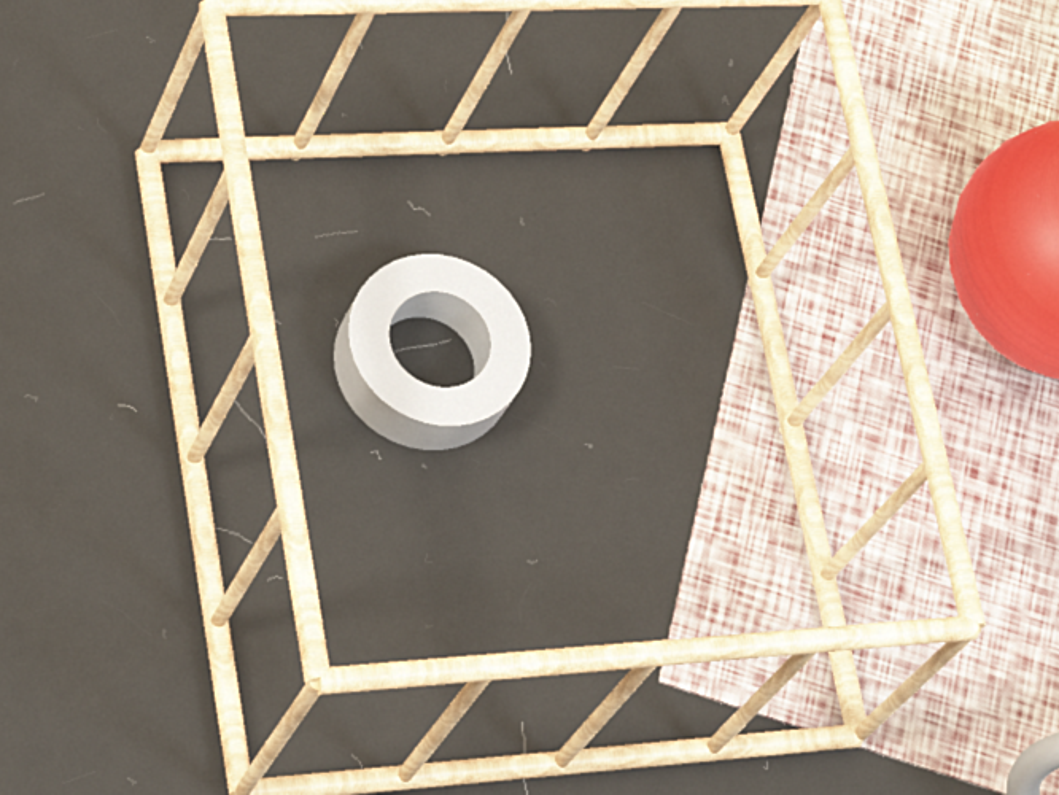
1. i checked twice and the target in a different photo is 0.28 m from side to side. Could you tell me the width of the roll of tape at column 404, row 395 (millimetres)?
56
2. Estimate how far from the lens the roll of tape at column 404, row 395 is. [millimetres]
1188
